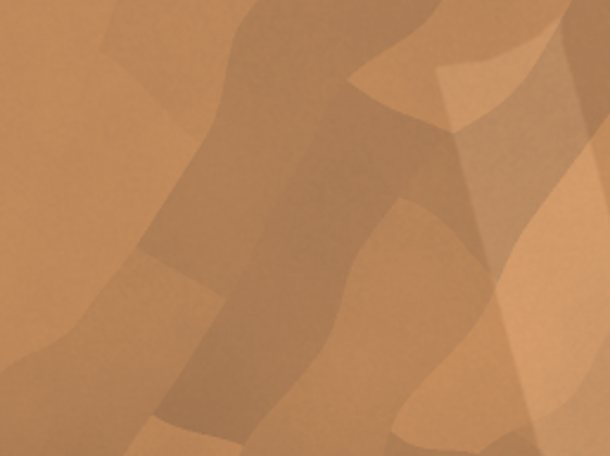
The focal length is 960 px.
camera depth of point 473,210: 12.6 cm
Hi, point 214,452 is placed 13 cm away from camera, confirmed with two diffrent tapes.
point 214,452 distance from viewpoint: 13 cm
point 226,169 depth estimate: 12.4 cm
